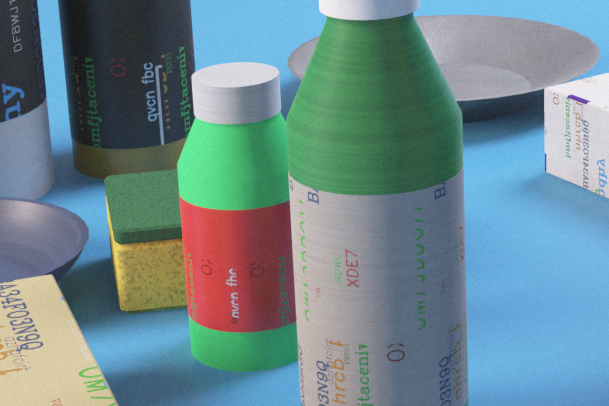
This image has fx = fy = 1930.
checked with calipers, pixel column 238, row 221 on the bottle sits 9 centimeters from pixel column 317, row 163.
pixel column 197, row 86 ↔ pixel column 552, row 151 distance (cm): 24
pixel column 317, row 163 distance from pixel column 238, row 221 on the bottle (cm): 9
